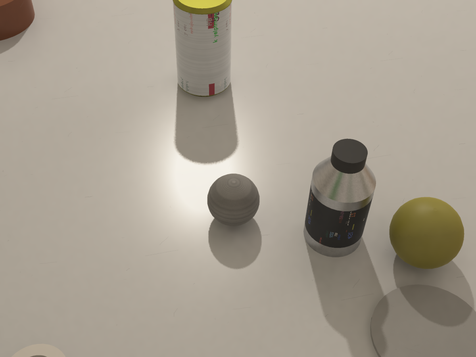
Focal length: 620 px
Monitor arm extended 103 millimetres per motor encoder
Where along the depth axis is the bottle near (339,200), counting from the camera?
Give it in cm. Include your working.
Real span ≈ 5.5 cm
Edge pixels: (310, 189), (370, 205)
Span in the image = √((370 − 310)² + (205 − 189)²) = 62 px
Depth = focal length × real span / span in the image = 620 × 5.5 / 62 = 55.0 cm
